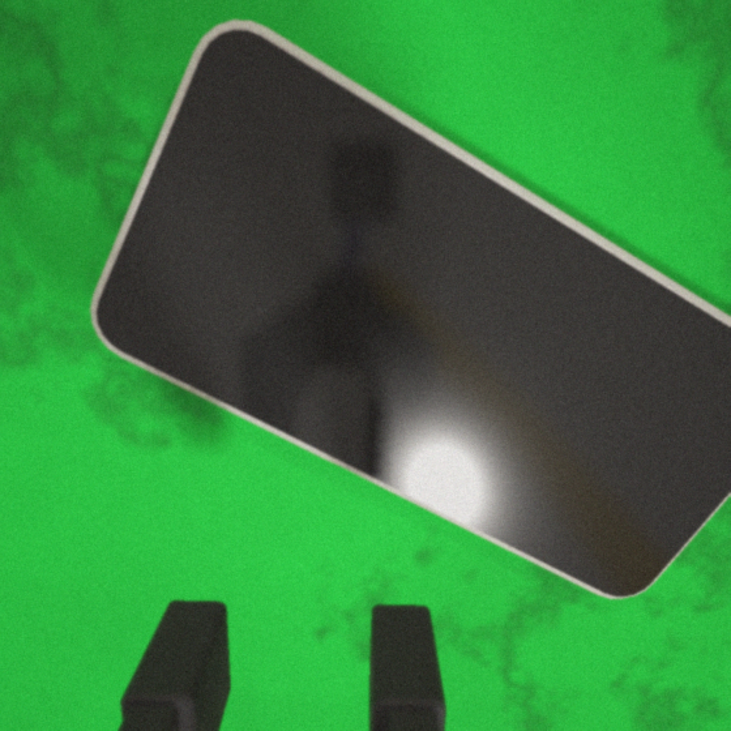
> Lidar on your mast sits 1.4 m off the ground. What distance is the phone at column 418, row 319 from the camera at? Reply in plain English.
Around 0.124 m.
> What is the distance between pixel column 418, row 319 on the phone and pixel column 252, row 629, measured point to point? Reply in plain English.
0.106 m or so.
